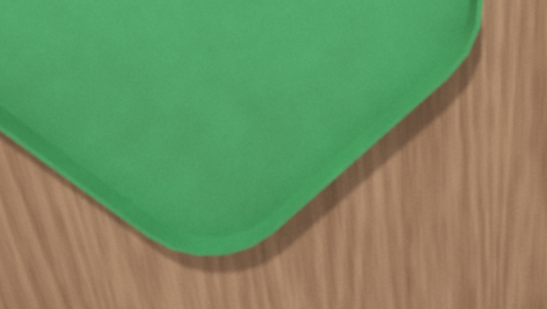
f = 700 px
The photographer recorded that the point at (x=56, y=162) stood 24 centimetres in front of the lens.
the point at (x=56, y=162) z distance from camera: 24 centimetres.
